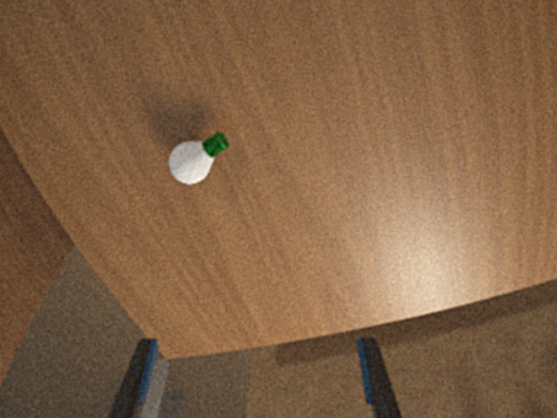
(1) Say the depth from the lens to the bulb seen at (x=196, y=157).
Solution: The distance between the lens and the bulb seen at (x=196, y=157) is 27.8 cm.
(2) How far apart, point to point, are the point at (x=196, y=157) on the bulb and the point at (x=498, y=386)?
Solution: The direct distance between the point at (x=196, y=157) on the bulb and the point at (x=498, y=386) works out to 57.5 cm.
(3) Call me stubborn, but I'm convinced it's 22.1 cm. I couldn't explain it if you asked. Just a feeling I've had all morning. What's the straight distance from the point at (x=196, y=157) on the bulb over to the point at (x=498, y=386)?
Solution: The segment joining the point at (x=196, y=157) on the bulb and the point at (x=498, y=386) has a length of 57.5 cm.
